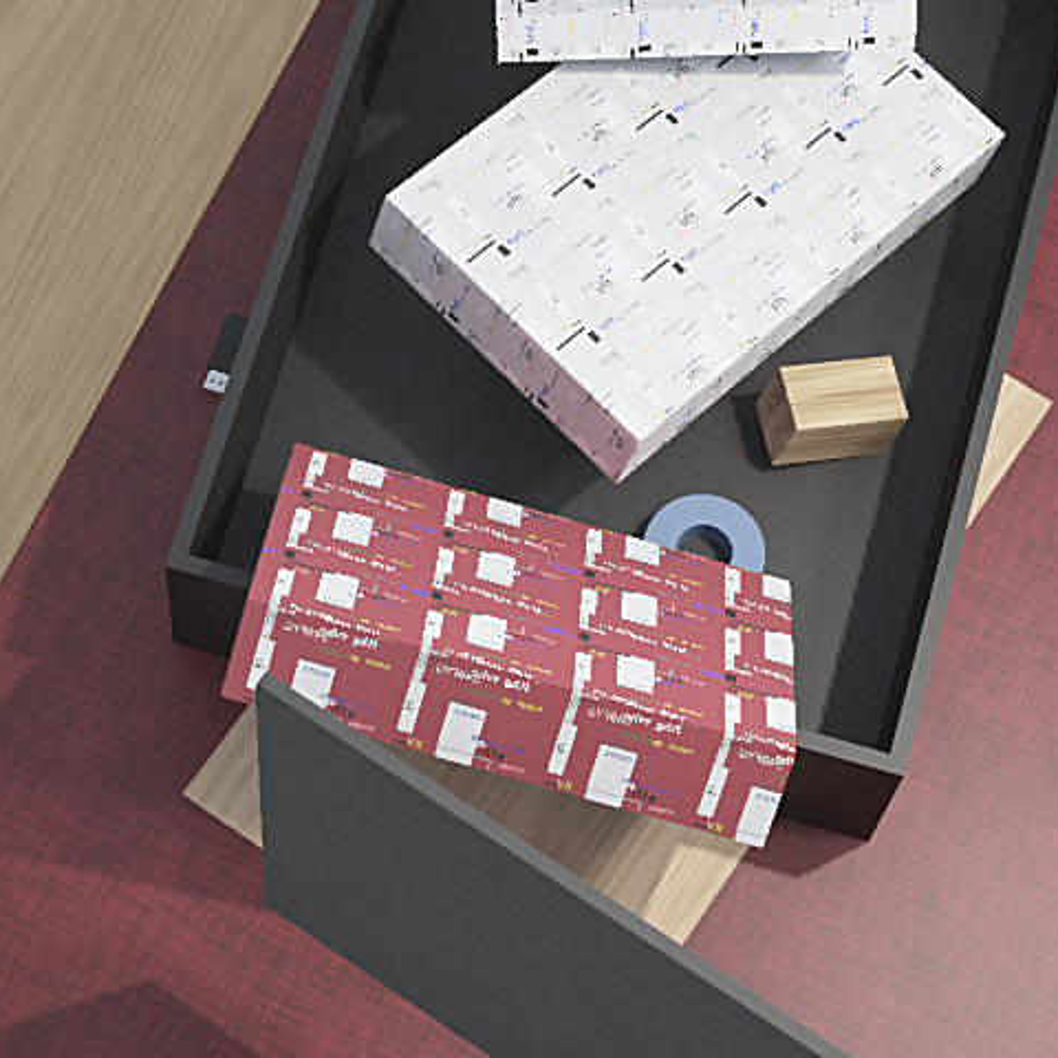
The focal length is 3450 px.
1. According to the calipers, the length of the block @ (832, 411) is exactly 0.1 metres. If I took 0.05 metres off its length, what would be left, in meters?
It works out to 0.05 metres.
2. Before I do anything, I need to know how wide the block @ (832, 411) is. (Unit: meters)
0.07 metres
